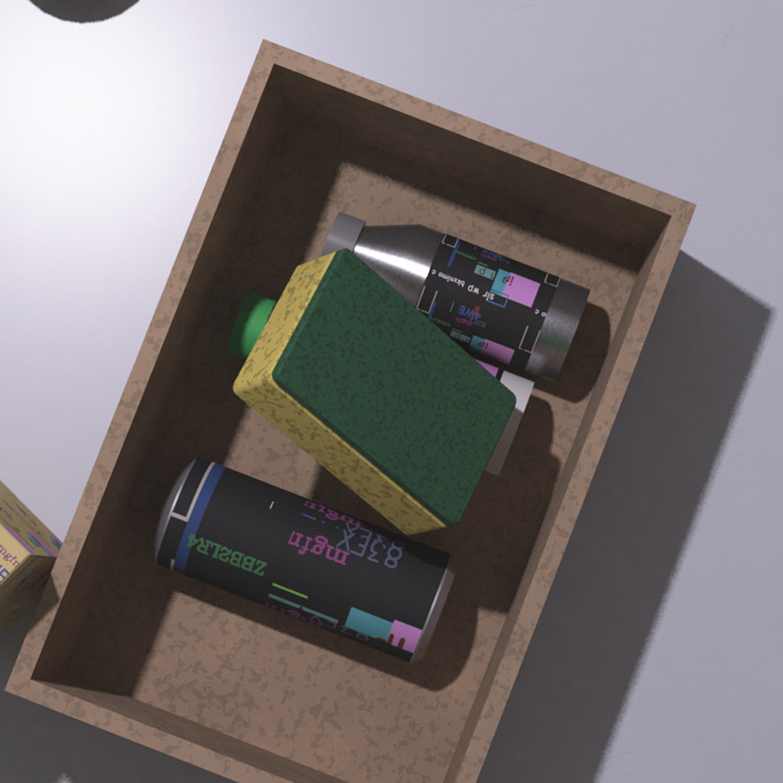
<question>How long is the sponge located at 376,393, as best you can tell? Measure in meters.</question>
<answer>~0.116 metres</answer>
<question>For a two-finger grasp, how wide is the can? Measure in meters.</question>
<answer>~0.052 metres</answer>
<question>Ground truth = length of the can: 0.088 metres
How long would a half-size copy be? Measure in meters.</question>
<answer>0.044 metres</answer>
